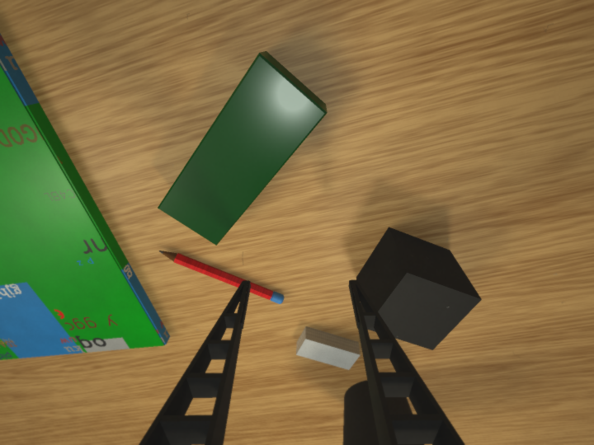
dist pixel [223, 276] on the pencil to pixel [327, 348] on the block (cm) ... 9.8
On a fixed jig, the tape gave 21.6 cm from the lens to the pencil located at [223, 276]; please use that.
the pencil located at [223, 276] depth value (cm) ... 21.6
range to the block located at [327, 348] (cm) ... 23.9
